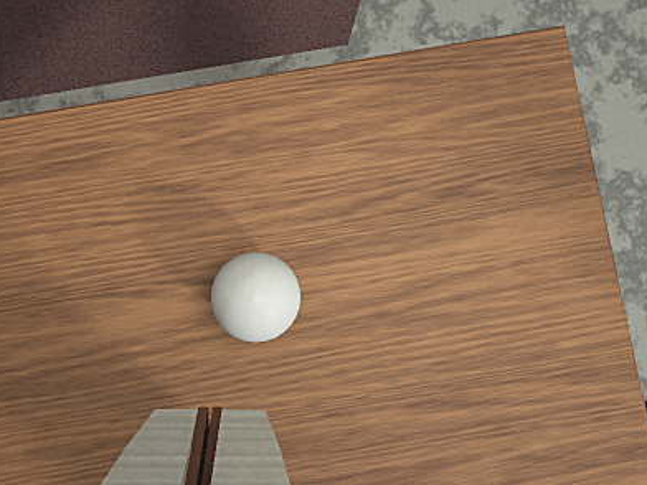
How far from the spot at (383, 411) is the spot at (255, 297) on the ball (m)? 0.097
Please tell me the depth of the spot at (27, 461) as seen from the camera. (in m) 0.292
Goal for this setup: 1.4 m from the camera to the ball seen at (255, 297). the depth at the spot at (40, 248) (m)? 0.298
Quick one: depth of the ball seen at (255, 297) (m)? 0.262
